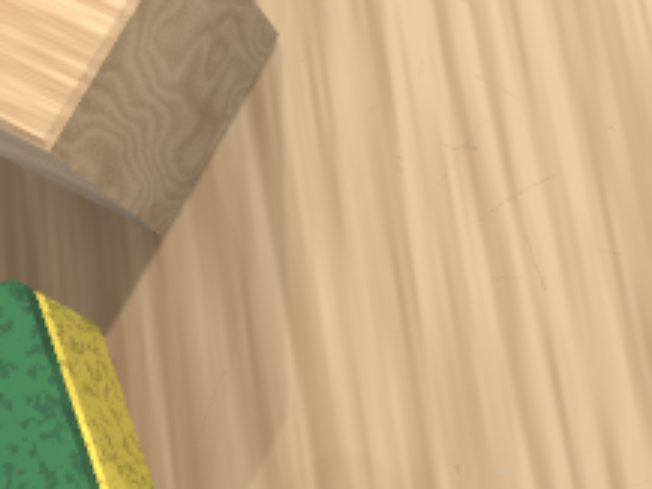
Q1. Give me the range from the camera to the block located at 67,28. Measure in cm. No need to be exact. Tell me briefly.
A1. 23 cm, roughly.

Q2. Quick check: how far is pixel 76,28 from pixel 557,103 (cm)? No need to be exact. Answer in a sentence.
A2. They're about 8 cm apart.

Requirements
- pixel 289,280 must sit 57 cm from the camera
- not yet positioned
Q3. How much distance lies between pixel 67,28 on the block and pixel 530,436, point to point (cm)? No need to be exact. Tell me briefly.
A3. Roughly 10 cm.

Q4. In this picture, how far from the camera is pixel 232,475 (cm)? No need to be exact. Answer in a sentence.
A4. Its depth is about 25 cm.

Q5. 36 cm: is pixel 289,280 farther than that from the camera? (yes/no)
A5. no

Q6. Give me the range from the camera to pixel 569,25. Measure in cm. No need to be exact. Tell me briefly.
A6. About 25 cm.

